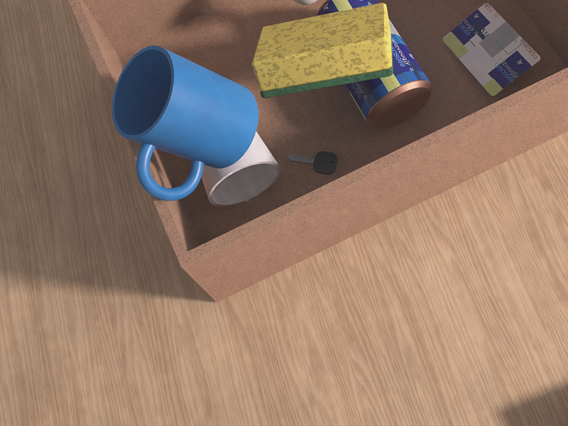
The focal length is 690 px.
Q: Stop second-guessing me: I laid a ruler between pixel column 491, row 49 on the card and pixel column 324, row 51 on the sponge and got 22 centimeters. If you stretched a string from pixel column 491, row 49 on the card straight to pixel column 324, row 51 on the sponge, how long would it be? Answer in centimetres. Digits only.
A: 22
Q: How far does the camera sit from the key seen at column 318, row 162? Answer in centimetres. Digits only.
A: 74.8
